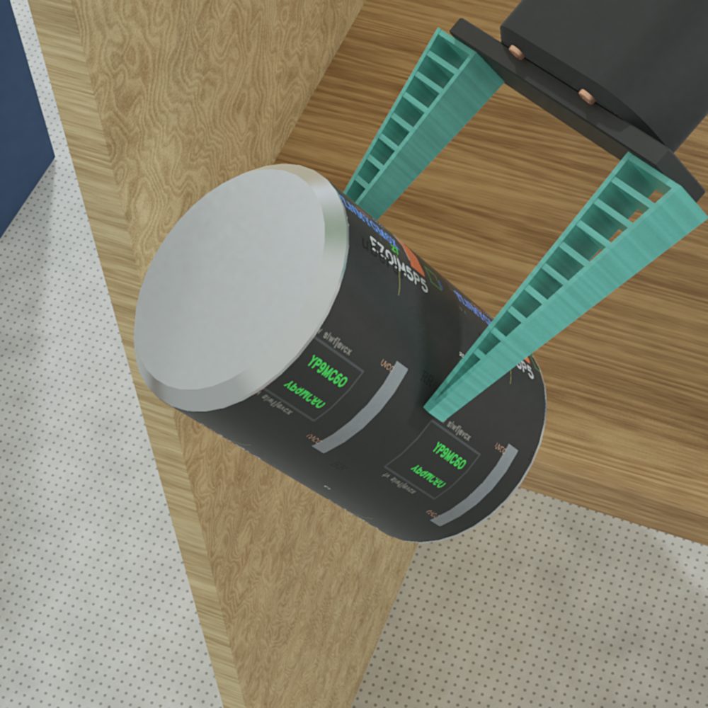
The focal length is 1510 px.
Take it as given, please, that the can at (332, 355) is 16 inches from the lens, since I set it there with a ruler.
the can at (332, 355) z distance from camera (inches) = 16
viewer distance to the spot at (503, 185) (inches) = 34.4
